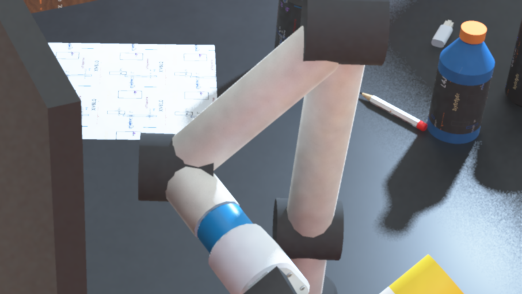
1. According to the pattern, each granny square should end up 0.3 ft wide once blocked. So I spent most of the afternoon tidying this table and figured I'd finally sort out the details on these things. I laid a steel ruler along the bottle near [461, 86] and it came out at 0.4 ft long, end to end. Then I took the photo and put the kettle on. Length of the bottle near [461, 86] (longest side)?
It's 0.4 ft long.
